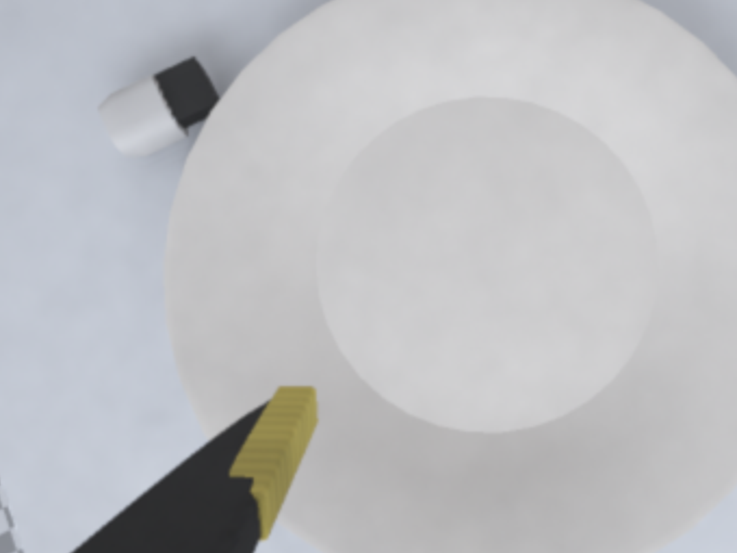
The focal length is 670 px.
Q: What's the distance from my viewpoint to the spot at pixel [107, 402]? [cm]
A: 24.7
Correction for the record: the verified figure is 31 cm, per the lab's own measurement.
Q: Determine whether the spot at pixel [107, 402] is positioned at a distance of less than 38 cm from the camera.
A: yes
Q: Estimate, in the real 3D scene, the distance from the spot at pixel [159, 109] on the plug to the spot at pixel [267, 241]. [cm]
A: 7.6
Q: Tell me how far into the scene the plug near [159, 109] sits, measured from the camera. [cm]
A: 30.8
